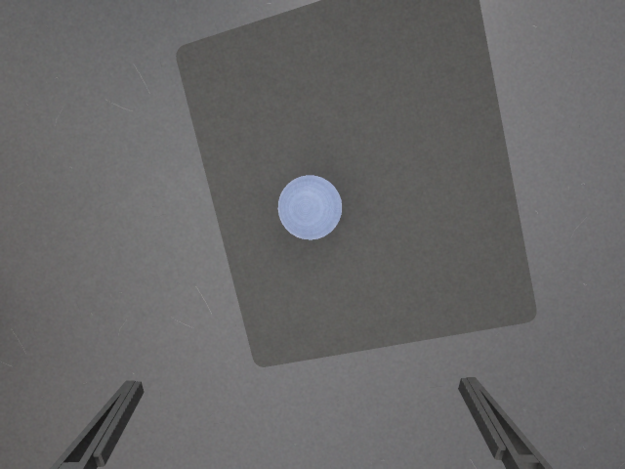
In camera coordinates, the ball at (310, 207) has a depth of 10.2 in.
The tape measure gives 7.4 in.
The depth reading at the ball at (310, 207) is 7.4 in.
